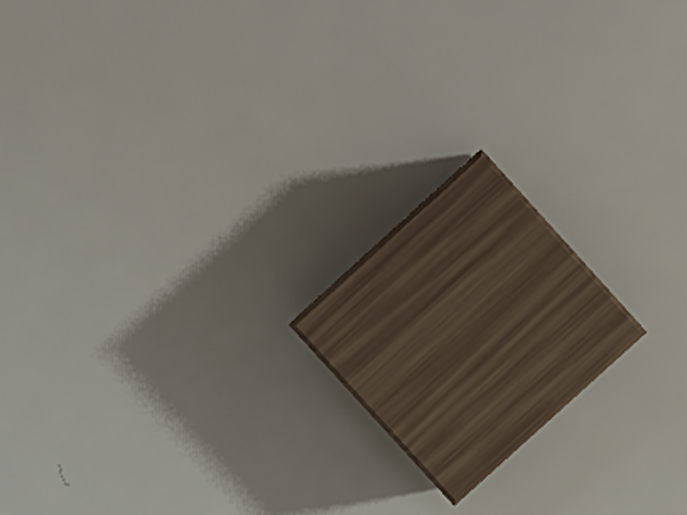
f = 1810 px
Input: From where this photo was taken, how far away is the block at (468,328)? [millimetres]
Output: 311 mm
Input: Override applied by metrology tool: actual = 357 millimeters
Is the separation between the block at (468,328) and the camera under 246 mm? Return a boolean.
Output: False
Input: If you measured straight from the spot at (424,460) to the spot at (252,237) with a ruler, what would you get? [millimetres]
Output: 63 mm
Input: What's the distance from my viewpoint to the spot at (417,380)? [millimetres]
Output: 358 mm
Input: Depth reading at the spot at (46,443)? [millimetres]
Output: 388 mm
